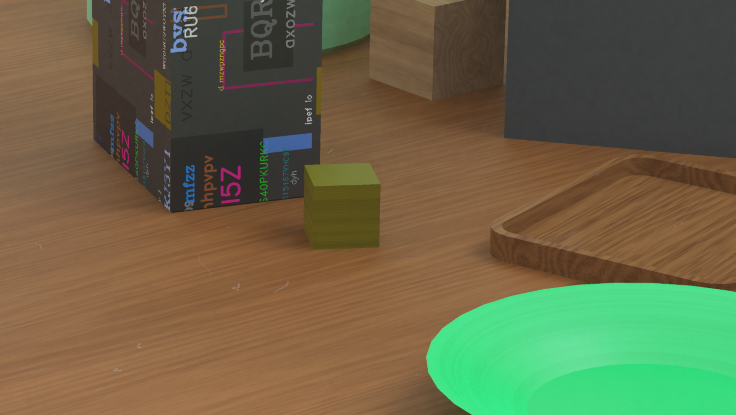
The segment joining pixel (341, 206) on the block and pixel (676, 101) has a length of 19 cm.
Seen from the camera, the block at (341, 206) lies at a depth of 116.5 cm.
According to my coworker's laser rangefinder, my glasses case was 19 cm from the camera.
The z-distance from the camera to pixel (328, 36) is 141.4 cm.
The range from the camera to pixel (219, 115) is 120 cm.
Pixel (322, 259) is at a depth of 115.9 cm.
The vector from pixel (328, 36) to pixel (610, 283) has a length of 31.8 cm.
